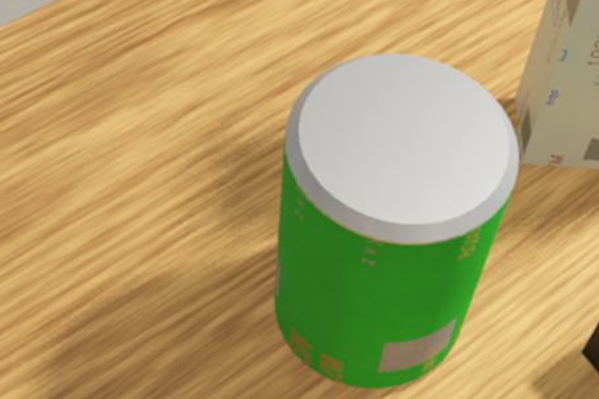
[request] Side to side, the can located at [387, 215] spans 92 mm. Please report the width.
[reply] 92 mm
